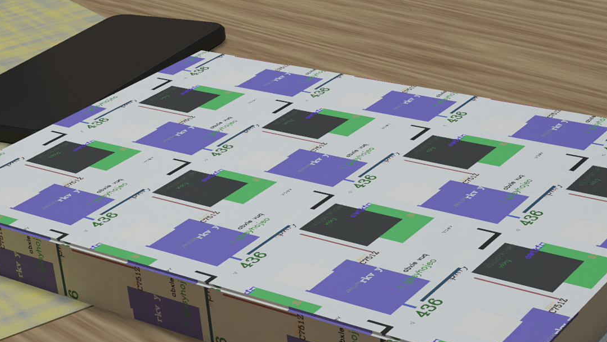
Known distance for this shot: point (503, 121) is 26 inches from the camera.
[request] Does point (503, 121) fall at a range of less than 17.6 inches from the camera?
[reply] No.
